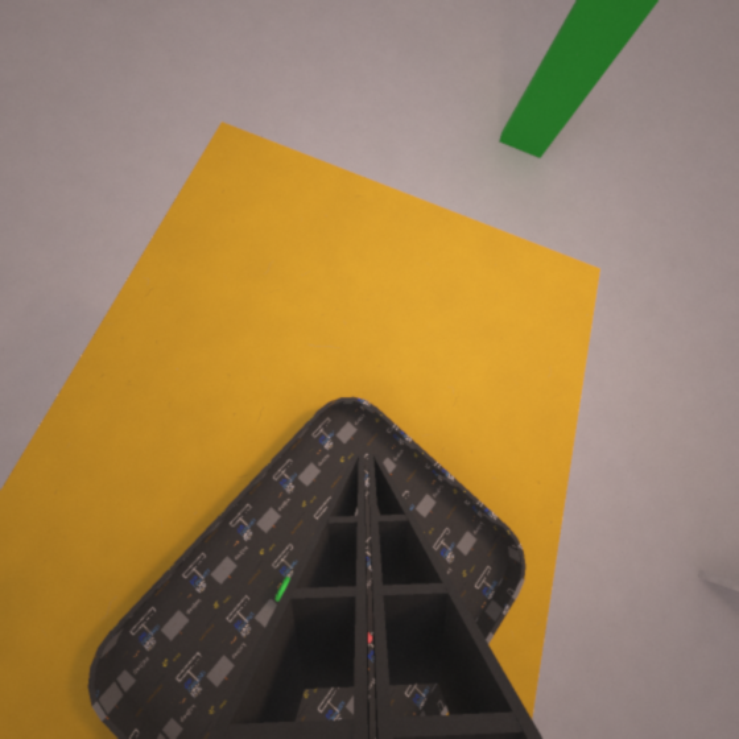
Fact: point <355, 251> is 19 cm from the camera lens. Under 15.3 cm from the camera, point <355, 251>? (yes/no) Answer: no
